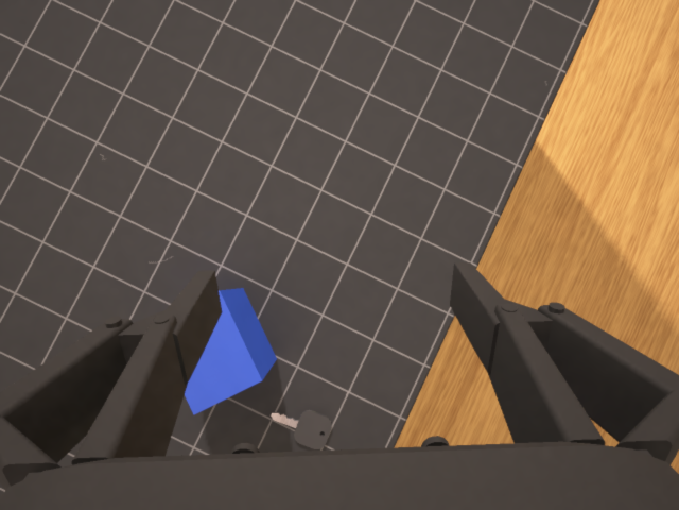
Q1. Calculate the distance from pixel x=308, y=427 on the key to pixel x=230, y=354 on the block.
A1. Estimated: 10.9 cm.

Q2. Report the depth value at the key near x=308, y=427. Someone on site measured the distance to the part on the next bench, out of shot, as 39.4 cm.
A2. Maybe 31.9 cm.

